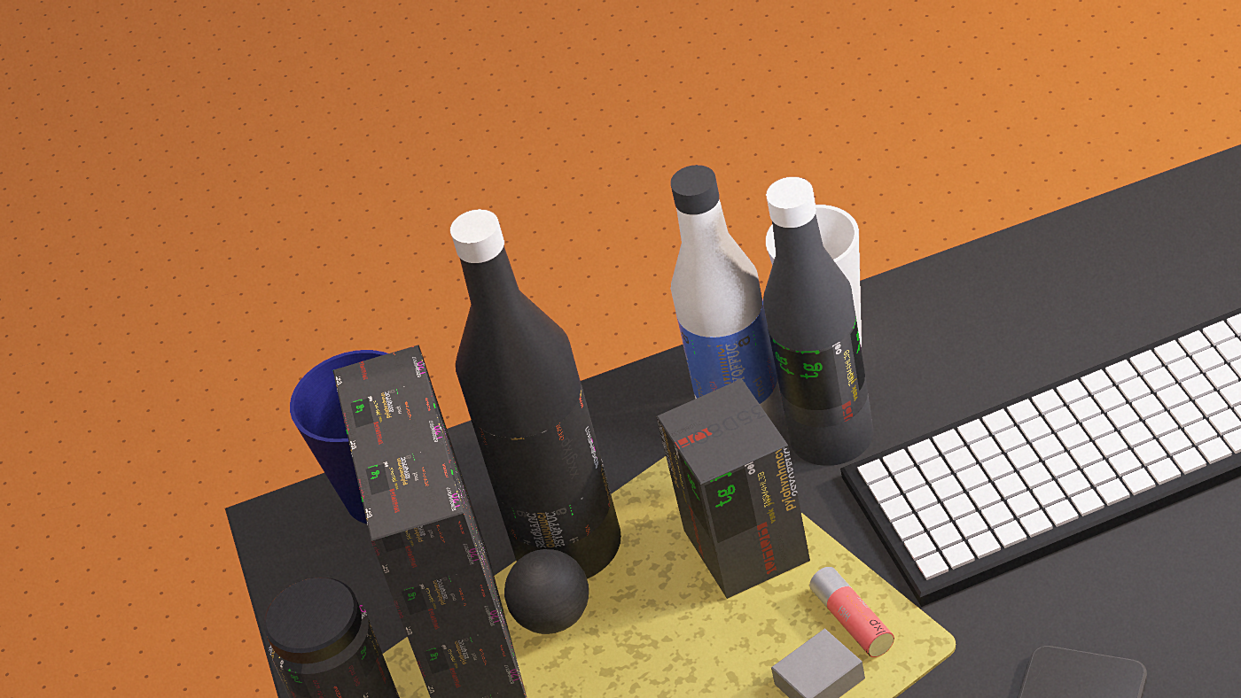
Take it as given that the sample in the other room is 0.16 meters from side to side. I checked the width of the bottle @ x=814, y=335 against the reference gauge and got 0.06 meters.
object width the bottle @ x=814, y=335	0.06 meters
